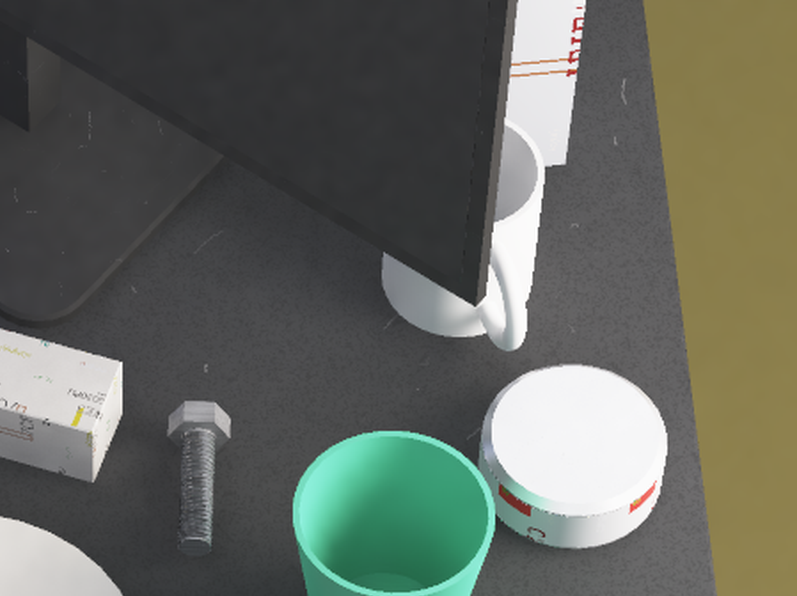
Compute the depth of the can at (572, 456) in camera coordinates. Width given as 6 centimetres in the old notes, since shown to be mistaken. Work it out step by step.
Real size ≈ 8.3 cm
Edges: (482, 446), (663, 466)
Size in the image = √((663 − 482)² + (466 − 446)²) = 182 px
Focal length ≈ 4740 px
Distance from the camera = focal length × real size ÷ size in the image = 4740 × 8.3 ÷ 182 = 216.2 cm
